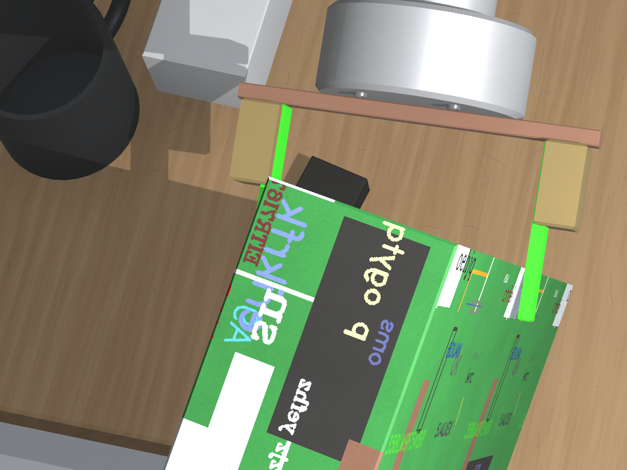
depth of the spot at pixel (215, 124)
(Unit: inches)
Looks like 42.4 in.

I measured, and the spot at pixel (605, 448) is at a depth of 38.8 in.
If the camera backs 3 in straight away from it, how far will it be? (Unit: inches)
That would be 41.8 in.

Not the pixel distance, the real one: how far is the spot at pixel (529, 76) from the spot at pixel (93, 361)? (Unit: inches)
Straight line: 15.4 in.

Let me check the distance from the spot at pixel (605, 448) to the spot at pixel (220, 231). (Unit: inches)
Straight line: 9.1 in.

